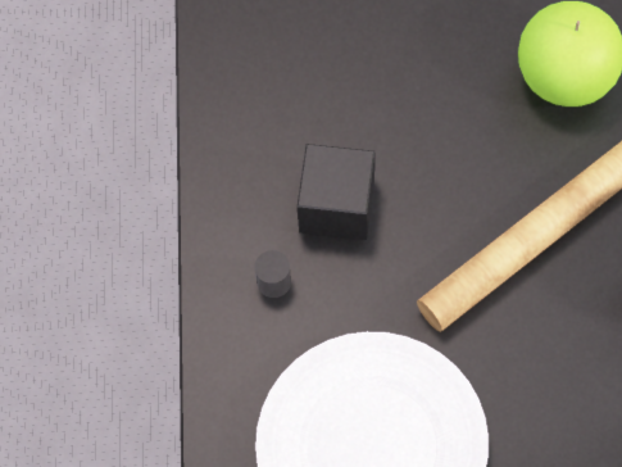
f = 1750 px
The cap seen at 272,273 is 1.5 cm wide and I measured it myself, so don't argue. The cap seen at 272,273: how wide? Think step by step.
Actual size = 1.5 cm, as given
No estimate is needed, so the answer is 1.5 cm.
